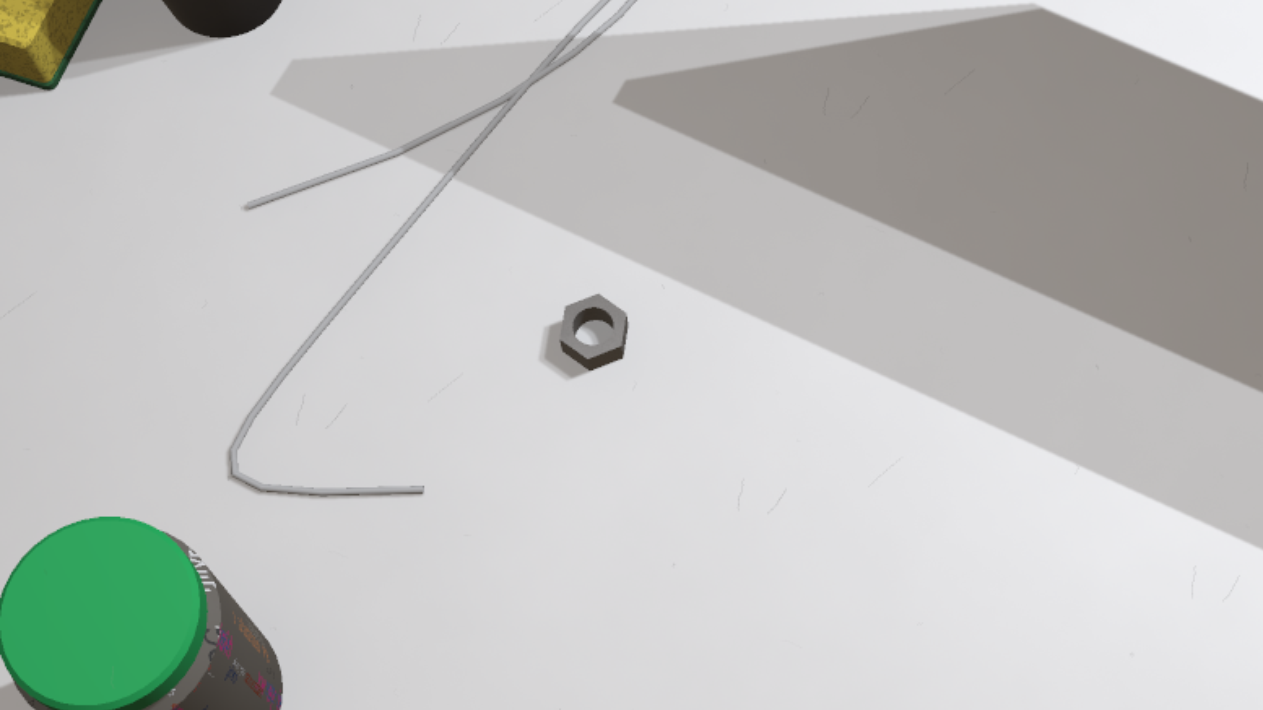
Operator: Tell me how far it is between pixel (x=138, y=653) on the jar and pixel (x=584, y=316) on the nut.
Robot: 251 millimetres
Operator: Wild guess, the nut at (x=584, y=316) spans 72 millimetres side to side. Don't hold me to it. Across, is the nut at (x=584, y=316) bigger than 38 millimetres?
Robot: No
